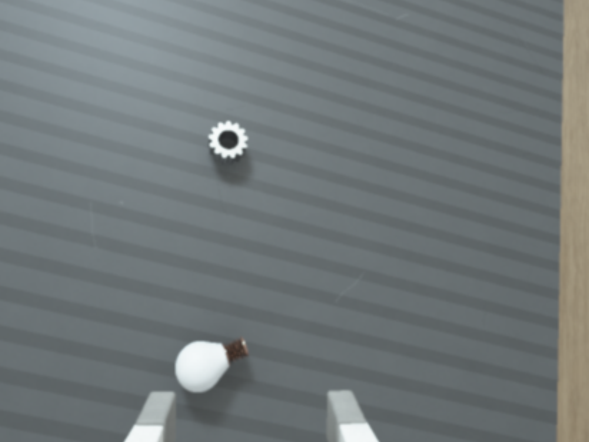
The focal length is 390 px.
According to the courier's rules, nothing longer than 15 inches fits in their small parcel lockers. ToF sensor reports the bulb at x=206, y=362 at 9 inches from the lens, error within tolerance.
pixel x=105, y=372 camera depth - 9 inches
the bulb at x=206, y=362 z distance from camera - 9 inches
